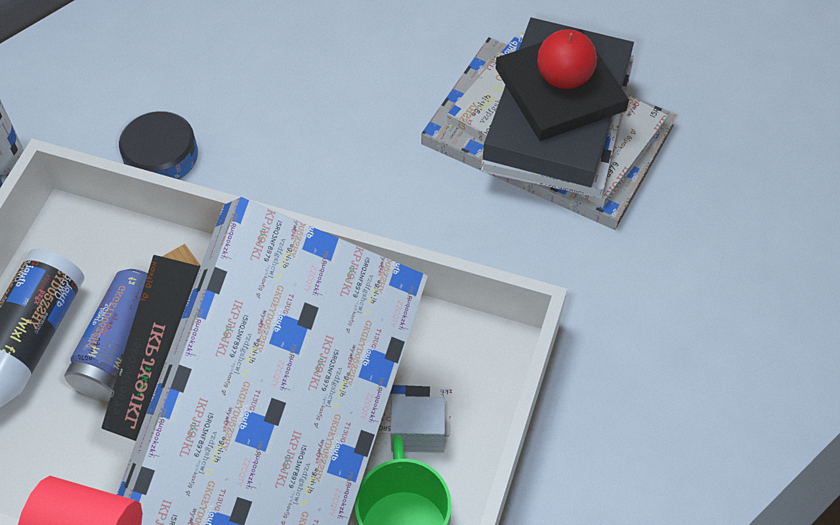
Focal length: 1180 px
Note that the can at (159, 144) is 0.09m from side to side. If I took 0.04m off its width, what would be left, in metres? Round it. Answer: 0.05m
